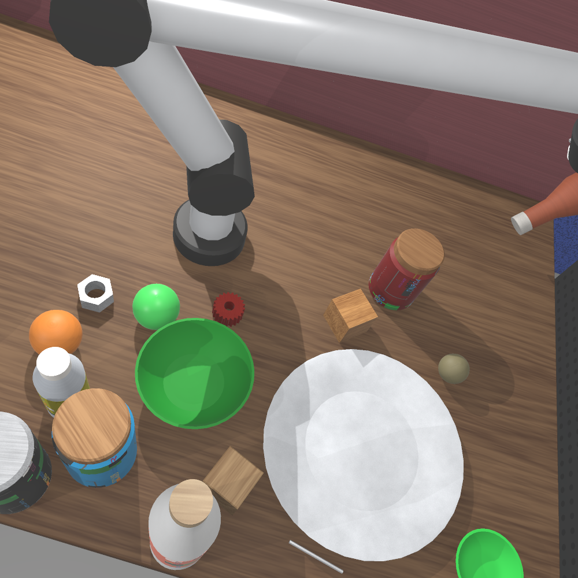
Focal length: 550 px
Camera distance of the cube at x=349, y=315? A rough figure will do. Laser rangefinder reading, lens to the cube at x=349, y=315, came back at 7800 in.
I think there's been a mix-up: it looks like 28 in, not 7800 in.
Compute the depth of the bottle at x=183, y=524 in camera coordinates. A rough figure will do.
around 15 in
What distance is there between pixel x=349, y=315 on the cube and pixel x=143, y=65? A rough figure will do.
around 15 in
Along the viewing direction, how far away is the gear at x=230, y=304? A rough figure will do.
around 28 in
